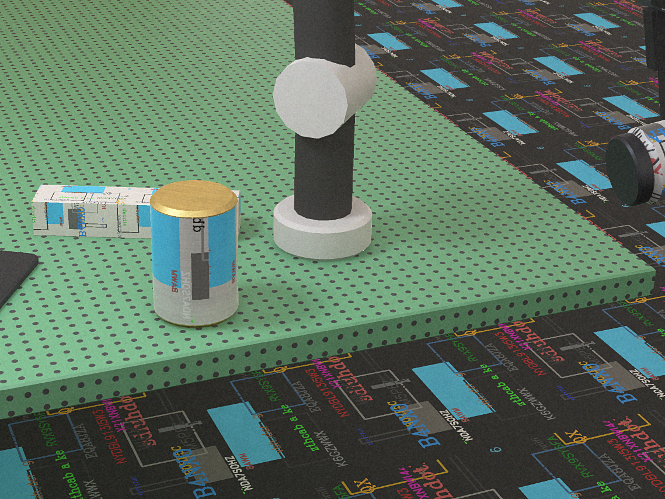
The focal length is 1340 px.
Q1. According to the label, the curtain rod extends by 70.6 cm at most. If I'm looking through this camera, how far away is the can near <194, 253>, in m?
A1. 1.119

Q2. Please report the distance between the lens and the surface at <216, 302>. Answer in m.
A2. 1.146

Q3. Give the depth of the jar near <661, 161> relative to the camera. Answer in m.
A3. 1.103

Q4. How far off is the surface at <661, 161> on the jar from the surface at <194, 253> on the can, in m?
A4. 0.393

